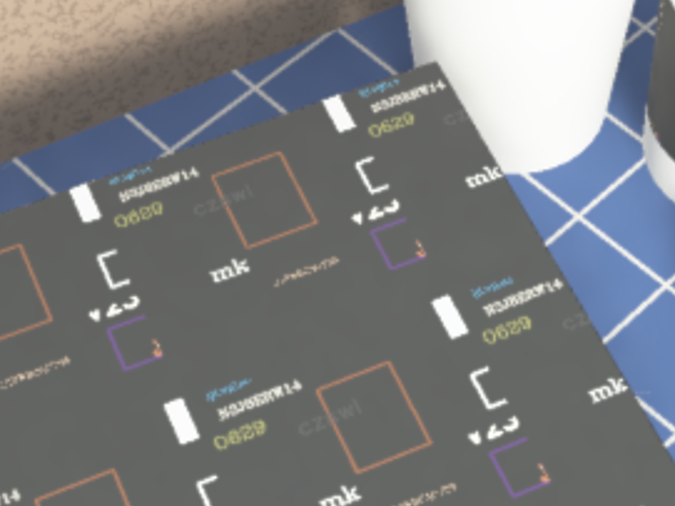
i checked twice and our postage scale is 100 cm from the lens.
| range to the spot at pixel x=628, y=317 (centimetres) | 51 |
